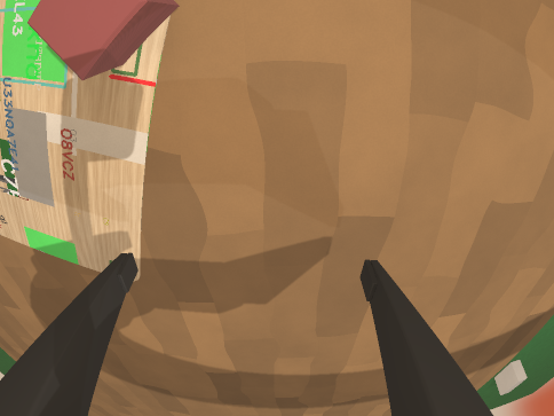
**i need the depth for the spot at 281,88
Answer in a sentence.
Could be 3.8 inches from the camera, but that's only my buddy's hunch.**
Relative to the camera, the spot at 281,88 sits at a depth of 4.6 inches.

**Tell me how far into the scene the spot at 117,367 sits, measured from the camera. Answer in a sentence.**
The distance from the camera to the spot at 117,367 is 10.9 inches.

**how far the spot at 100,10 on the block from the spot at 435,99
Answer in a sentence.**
In the real scene, the spot at 100,10 on the block and the spot at 435,99 are separated by 5.3 inches, point to point.

